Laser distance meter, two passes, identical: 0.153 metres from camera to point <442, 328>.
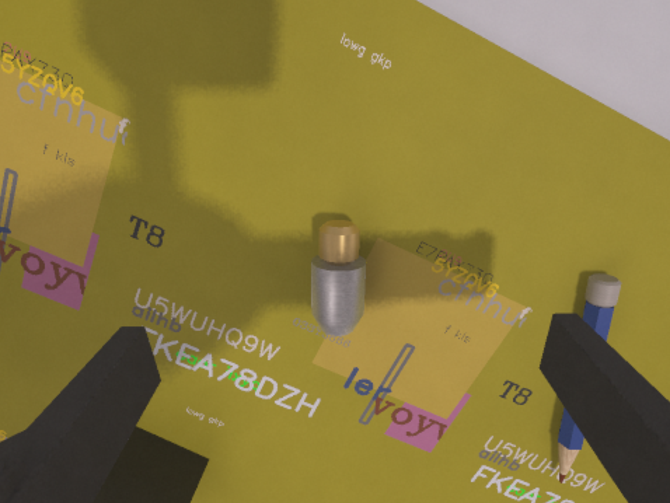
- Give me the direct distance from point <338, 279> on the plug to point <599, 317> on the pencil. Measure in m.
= 0.096
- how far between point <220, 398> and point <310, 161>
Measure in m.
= 0.11
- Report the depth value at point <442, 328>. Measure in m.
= 0.153
